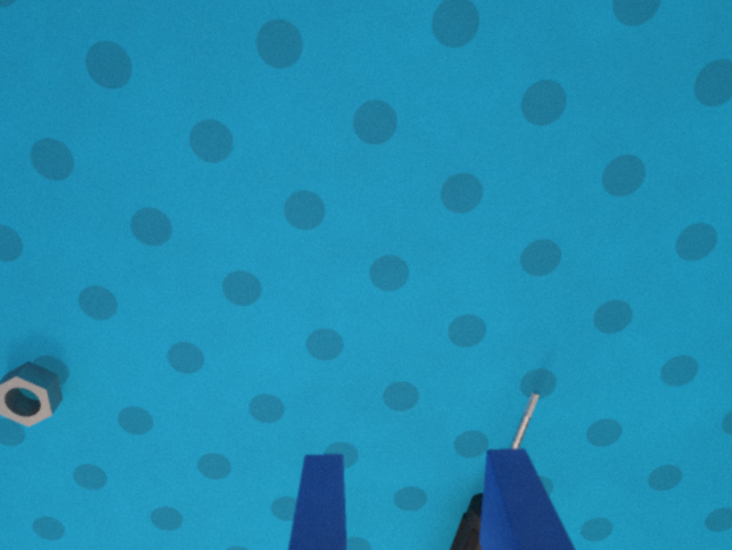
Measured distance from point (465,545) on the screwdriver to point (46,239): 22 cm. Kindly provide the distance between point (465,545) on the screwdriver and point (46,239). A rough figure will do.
22 cm.

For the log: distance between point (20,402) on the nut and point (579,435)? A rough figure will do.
Roughly 24 cm.

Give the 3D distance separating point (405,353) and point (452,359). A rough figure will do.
Roughly 2 cm.

